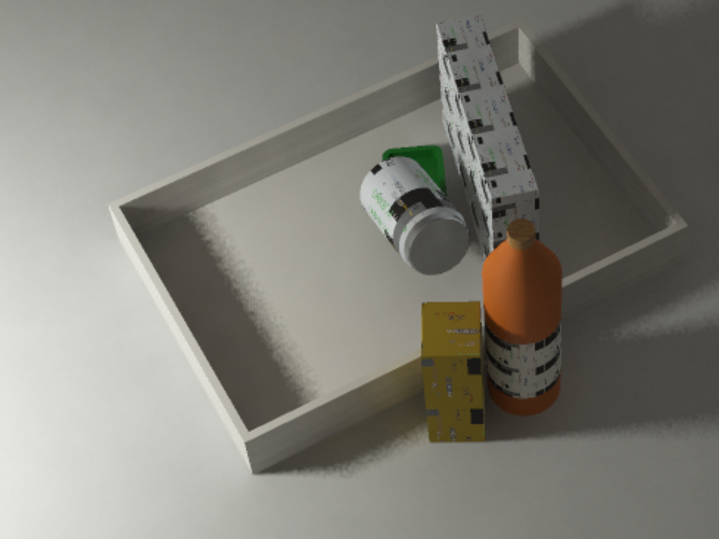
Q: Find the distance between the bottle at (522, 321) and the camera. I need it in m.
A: 2.08 m
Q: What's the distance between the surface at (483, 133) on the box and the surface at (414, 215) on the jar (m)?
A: 0.13 m
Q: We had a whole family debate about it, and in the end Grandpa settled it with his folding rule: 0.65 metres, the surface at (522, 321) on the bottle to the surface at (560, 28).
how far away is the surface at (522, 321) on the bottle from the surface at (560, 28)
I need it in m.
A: 0.65 m
